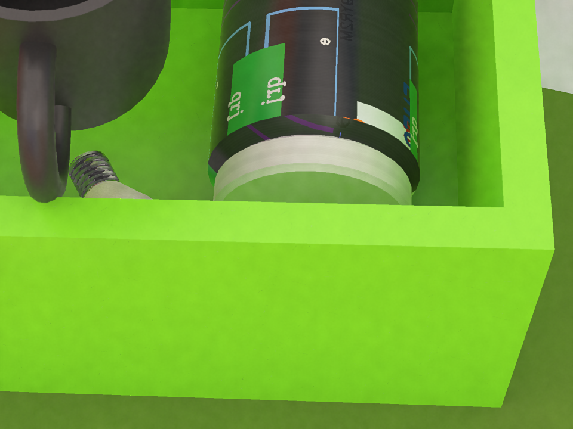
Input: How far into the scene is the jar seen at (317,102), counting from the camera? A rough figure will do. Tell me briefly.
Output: The depth is 0.4 meters.
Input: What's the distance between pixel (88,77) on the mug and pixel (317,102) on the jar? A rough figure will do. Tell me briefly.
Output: 0.09 meters
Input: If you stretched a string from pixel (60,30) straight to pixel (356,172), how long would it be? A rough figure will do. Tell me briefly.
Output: Close to 0.13 meters.
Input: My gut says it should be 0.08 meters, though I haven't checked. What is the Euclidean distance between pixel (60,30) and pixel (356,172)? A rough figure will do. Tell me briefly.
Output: That's roughly 0.13 meters.
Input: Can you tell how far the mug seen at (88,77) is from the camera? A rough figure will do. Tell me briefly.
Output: It's 0.35 meters away.
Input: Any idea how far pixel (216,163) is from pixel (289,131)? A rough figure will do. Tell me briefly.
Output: Roughly 0.04 meters.
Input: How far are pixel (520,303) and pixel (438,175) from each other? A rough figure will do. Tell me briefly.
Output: Around 0.13 meters.
